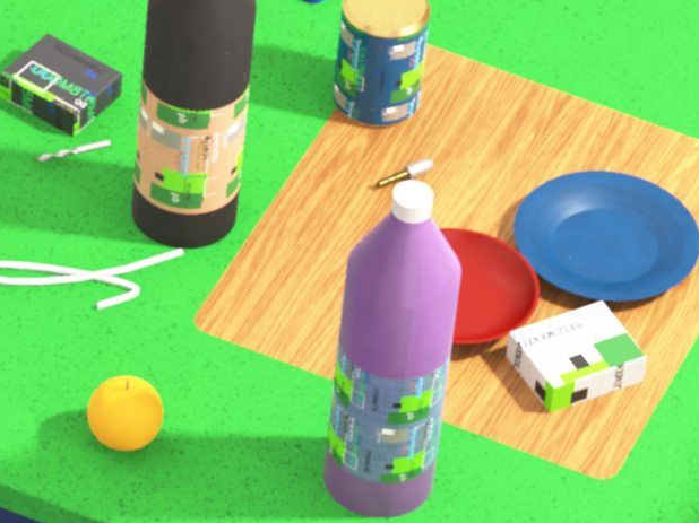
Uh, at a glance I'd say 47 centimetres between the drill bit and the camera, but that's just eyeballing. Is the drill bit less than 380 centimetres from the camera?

no

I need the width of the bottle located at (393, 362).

9 centimetres

